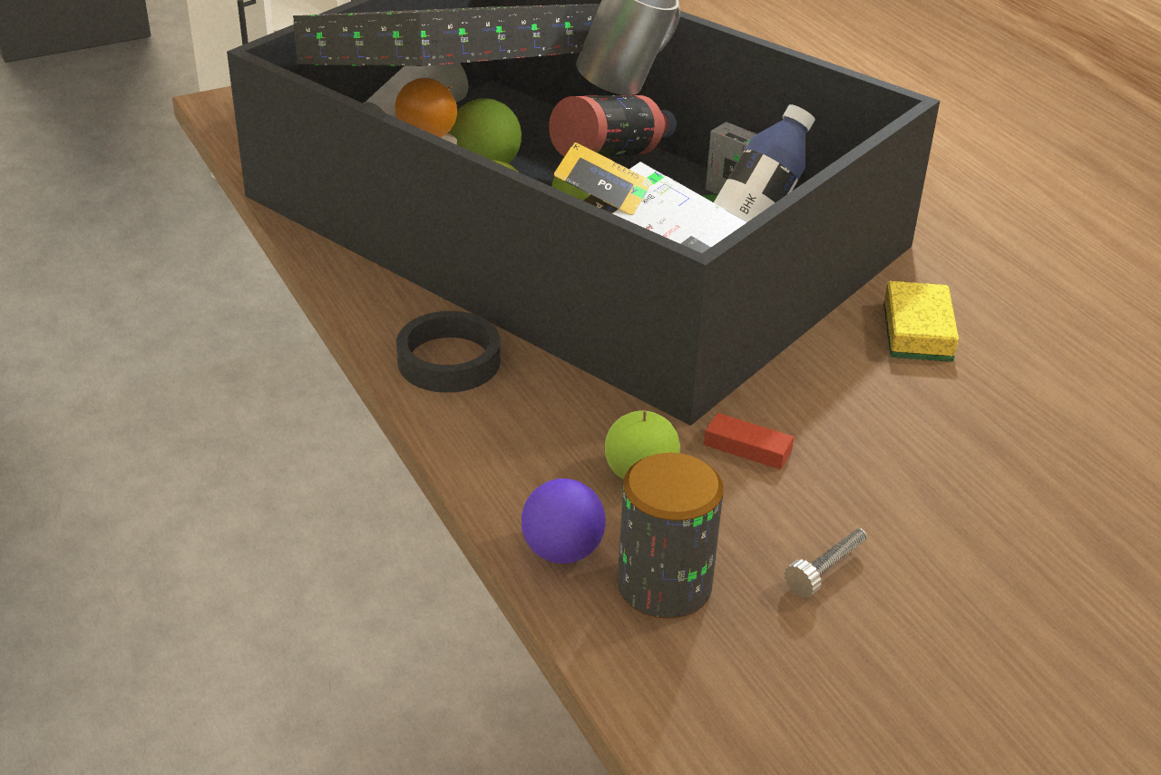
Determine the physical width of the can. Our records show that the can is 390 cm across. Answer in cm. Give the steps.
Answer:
390 cm can't be right, so I'll go by the picture.
Distance ≈ 108.8 cm
Edge pixels: (620, 531), (717, 539)
Size in the image = √((717 - 620)² + (539 - 531)²) = 97 px
Focal length ≈ 1470 px
Actual size = distance · size in the image / focal length = 108.8 · 97 / 1470 = 7.2 cm
